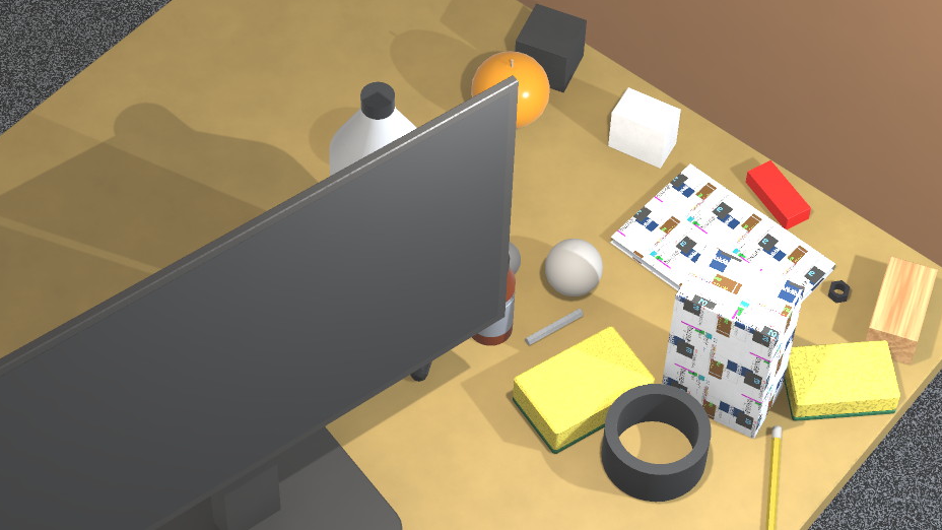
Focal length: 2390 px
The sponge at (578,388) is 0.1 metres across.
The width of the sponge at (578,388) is 0.1 metres.
